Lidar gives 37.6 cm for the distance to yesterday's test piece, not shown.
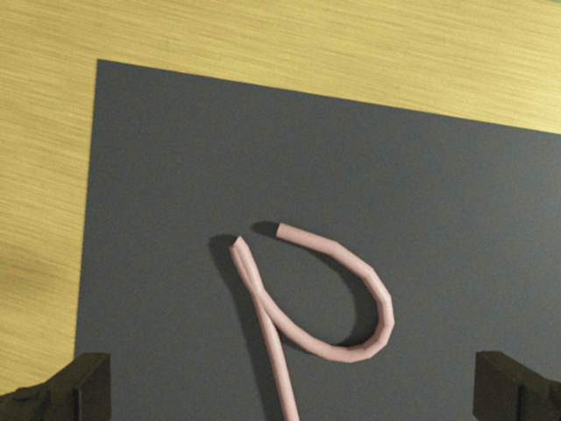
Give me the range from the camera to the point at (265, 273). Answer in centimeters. 19.7
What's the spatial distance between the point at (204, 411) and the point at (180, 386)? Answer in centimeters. 1.8
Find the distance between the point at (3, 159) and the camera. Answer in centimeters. 20.7
